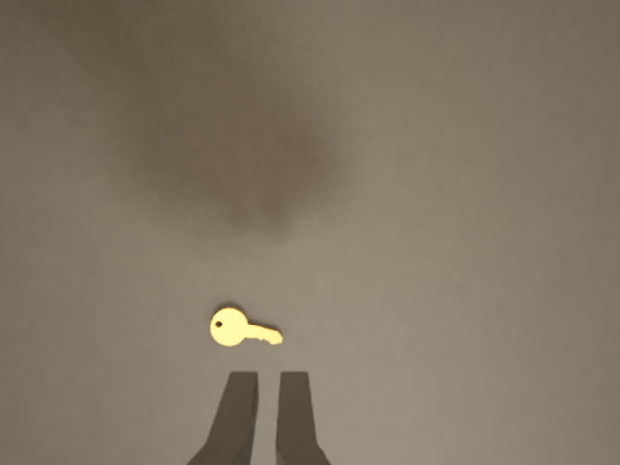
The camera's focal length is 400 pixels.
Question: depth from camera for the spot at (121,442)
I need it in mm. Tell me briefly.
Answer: The camera is separated from the spot at (121,442) by 200mm.

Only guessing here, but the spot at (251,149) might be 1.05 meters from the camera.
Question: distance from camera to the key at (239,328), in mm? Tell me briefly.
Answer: The camera sees the key at (239,328) at a depth of 200mm.

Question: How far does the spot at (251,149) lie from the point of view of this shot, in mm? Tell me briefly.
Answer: Relative to the camera, the spot at (251,149) sits at a depth of 208mm.

